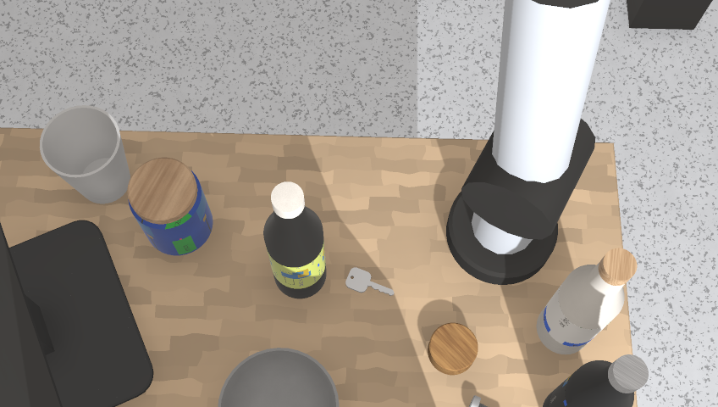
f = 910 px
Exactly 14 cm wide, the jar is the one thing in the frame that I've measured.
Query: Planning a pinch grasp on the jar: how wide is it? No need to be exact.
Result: 14 cm
